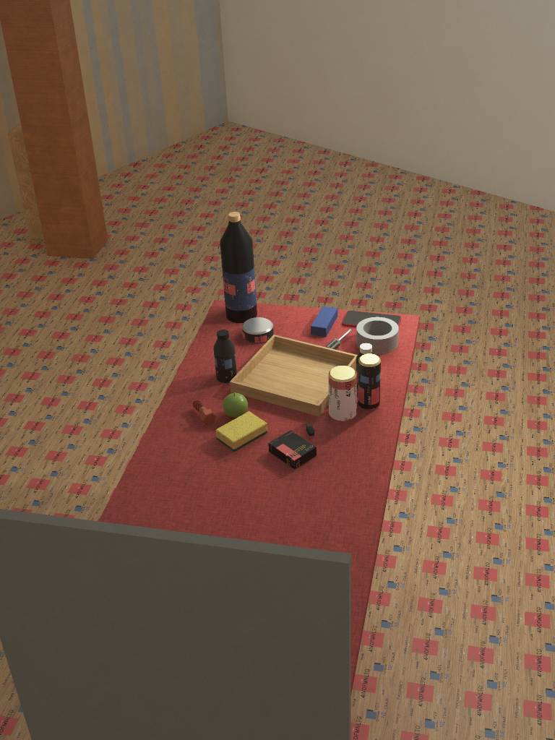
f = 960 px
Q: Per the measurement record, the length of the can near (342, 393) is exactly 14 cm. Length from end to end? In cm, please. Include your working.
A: Real size ≈ 14.0 cm (your figure)
No estimate is needed, so the answer is 14.0 cm.
